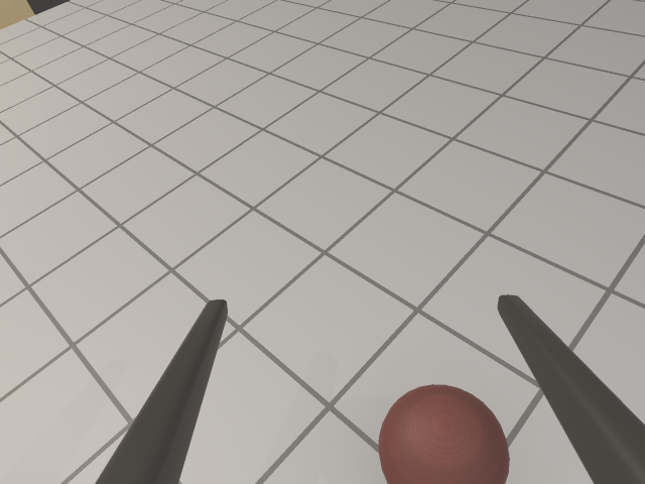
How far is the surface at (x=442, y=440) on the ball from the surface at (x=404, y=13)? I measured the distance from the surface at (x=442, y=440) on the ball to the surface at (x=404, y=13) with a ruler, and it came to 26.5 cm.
It's 26.5 cm.
